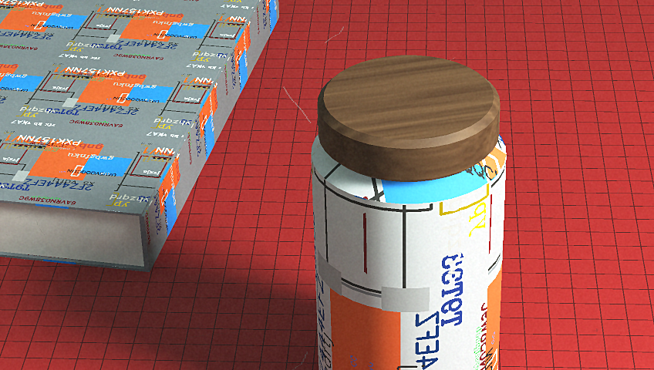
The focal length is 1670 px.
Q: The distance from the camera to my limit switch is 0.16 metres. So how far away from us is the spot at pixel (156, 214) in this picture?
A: 0.645 metres.
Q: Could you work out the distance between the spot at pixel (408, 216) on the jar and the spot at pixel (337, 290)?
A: 0.043 metres.
